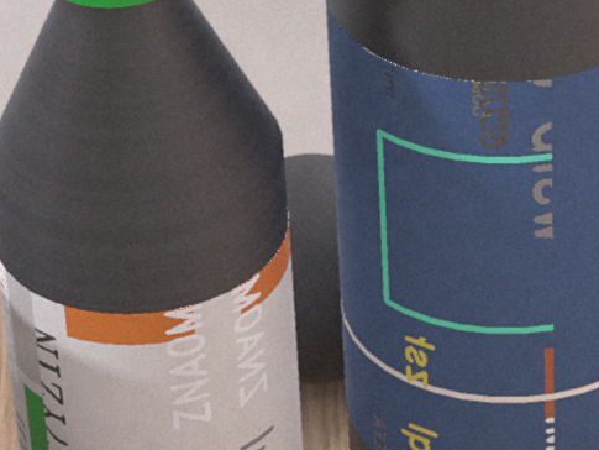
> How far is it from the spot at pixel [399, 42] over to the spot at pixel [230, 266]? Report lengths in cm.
Around 5.7 cm.
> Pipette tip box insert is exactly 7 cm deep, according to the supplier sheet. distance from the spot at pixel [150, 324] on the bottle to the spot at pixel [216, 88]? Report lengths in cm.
Around 5 cm.
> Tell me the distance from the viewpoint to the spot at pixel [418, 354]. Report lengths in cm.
Around 77.1 cm.
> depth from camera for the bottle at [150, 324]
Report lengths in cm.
Around 72.7 cm.
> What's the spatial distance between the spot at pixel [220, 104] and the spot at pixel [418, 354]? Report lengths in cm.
Around 8.4 cm.
